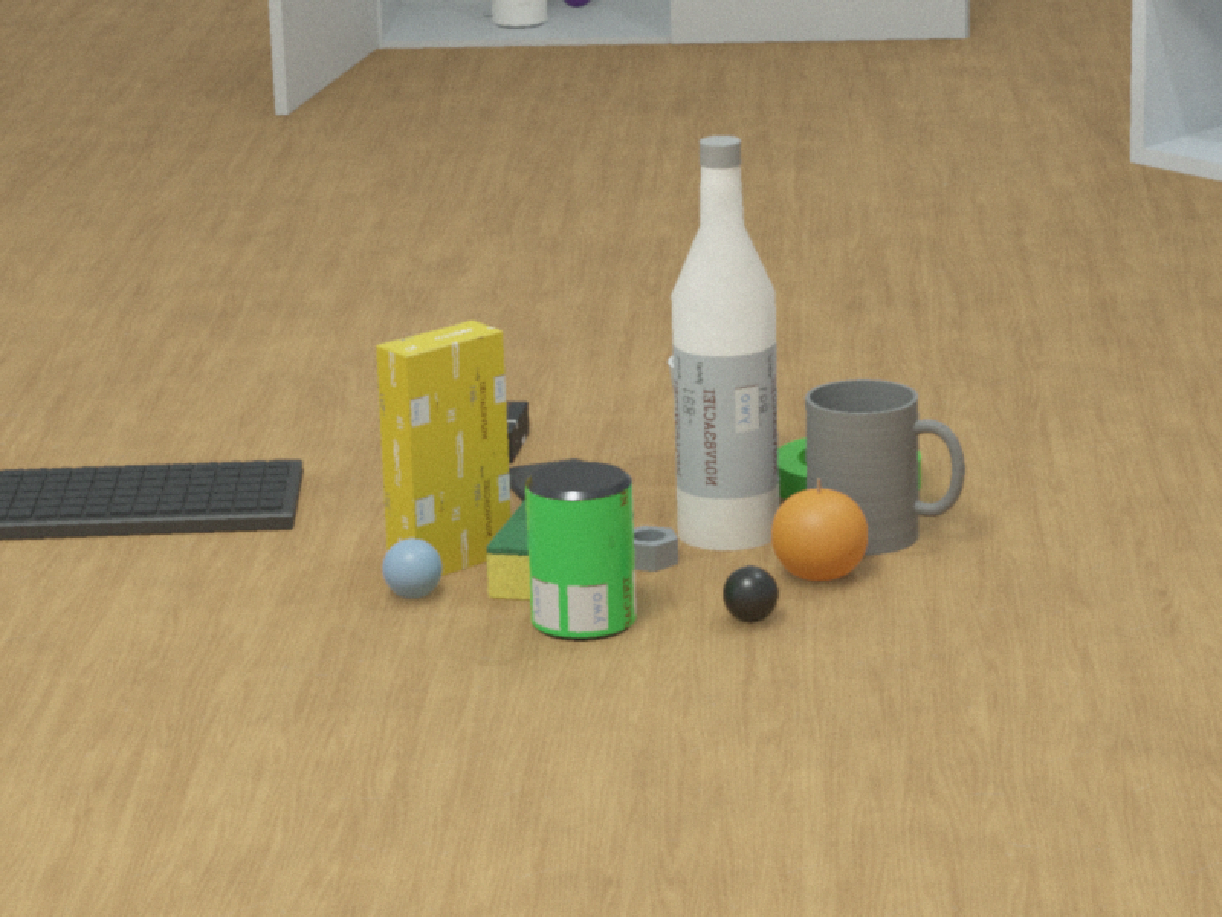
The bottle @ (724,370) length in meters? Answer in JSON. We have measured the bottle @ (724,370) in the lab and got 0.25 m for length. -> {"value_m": 0.25}
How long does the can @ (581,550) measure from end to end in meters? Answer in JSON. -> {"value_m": 0.1}
